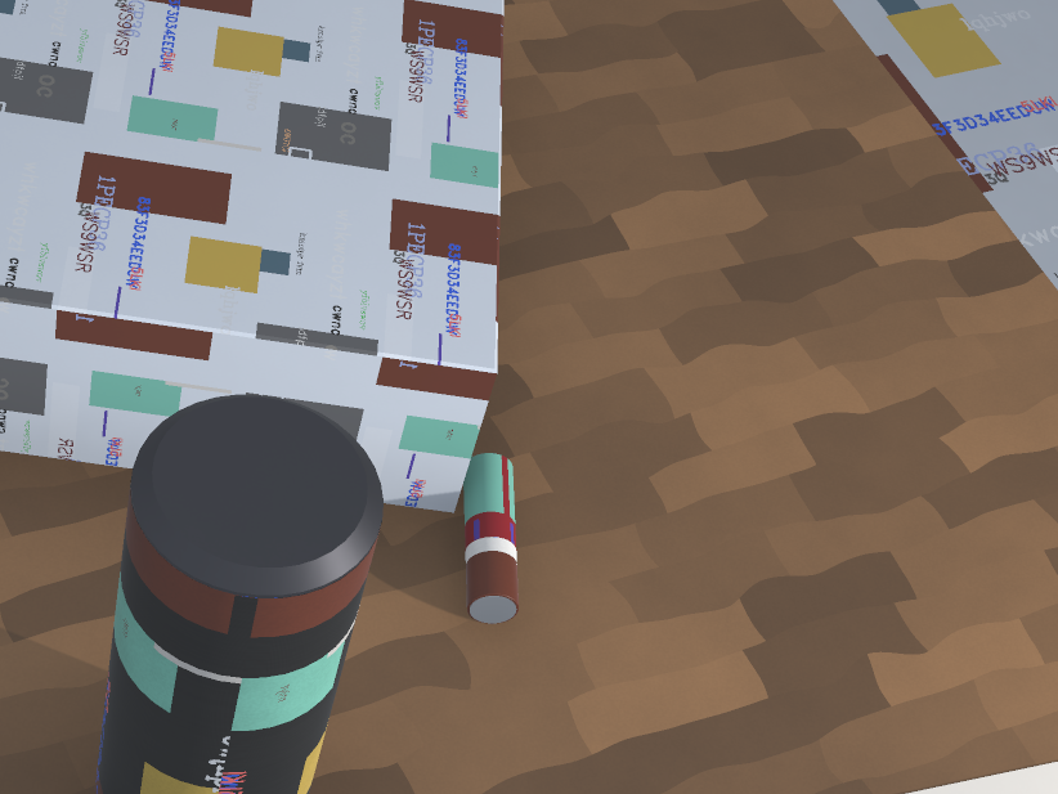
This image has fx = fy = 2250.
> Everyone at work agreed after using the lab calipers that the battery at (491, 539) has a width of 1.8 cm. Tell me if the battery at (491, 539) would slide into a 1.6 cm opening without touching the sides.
no
